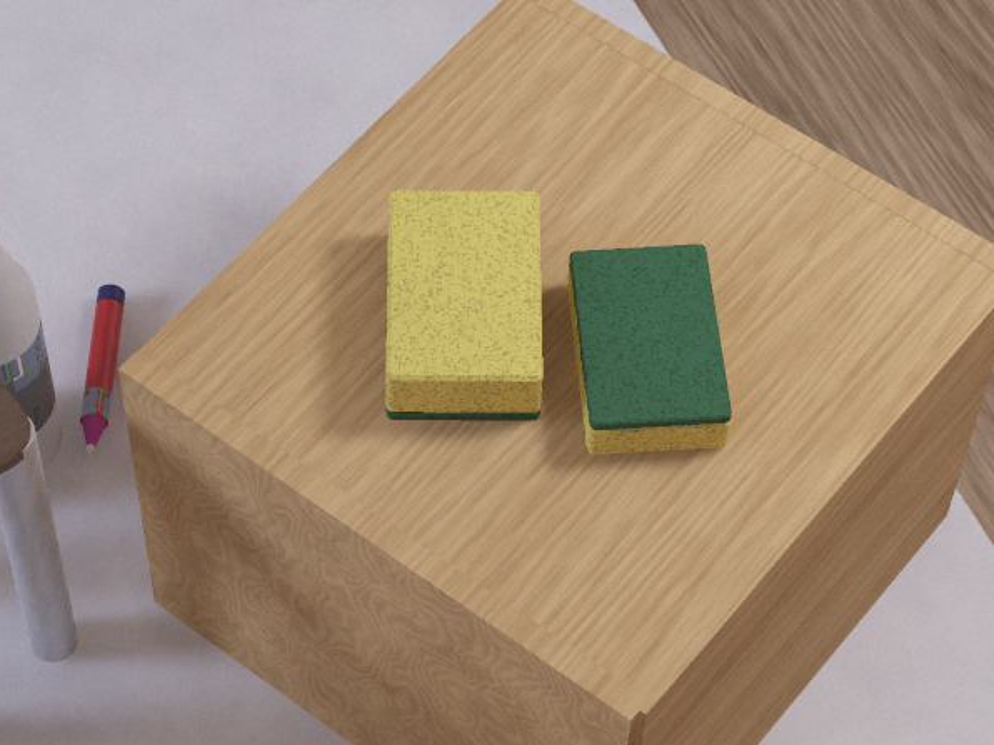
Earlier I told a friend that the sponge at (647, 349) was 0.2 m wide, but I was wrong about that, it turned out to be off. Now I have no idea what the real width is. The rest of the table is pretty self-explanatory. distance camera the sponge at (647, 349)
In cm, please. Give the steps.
Physical size ≈ 7.0 cm
Edge pixels: (575, 357), (719, 340)
Size in pixels = √((719 - 575)² + (357 - 340)²) = 145 px
Focal length ≈ 2790 px
Distance = focal length × physical size / size in pixels = 2790 × 7.0 / 145 = 134.7 cm
